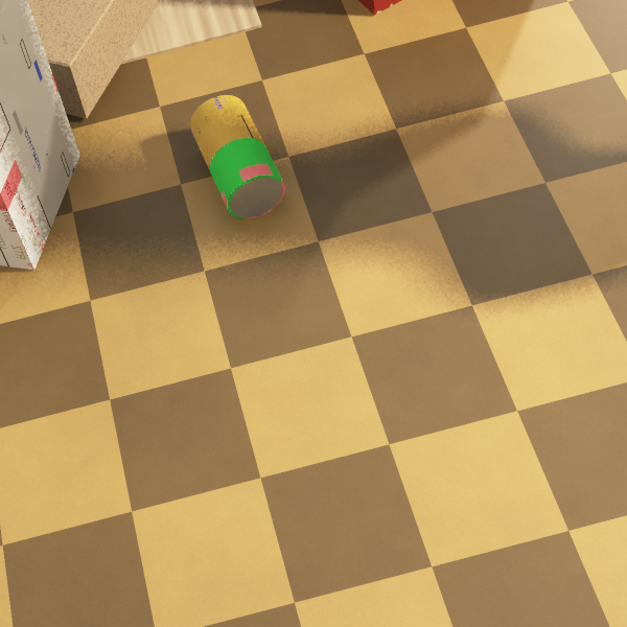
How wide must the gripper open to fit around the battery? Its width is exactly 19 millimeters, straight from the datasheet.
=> 19 millimeters
